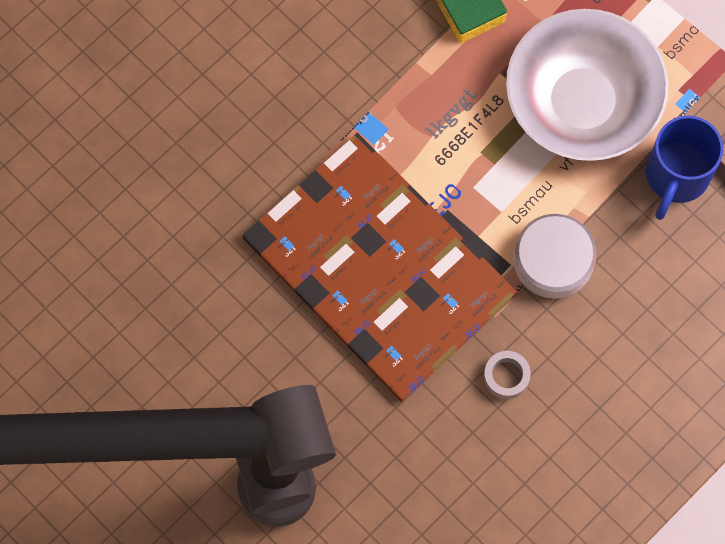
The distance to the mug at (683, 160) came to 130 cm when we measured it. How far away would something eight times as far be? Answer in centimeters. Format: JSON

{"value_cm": 1040}

